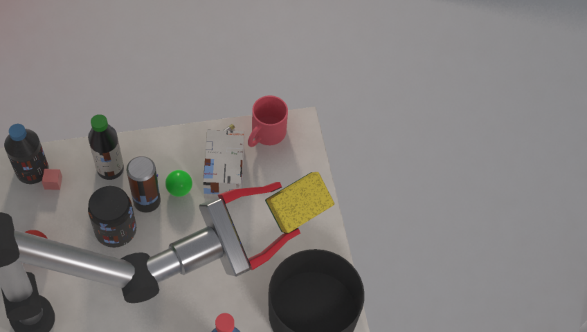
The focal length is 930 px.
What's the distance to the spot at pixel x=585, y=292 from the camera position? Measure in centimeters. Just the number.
271
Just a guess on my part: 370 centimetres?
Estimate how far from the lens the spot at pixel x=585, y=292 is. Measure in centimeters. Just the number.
271
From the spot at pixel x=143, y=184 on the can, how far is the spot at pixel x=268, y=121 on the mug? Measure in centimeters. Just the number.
34
